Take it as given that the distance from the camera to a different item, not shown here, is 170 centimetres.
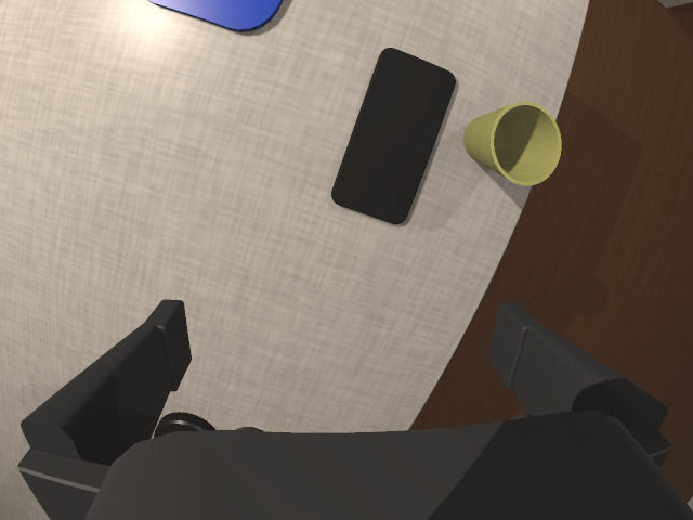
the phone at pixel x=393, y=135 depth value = 35.6 centimetres
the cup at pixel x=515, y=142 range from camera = 35 centimetres
